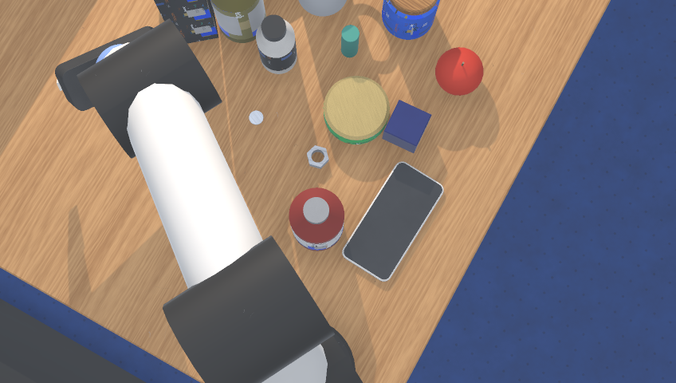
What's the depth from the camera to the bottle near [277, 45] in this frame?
47 inches from the camera.
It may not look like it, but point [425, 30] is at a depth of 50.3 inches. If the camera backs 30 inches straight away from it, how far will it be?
Going by the figure you gave, it's 80.3 inches.
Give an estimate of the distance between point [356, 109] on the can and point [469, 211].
Straight line: 7.7 inches.
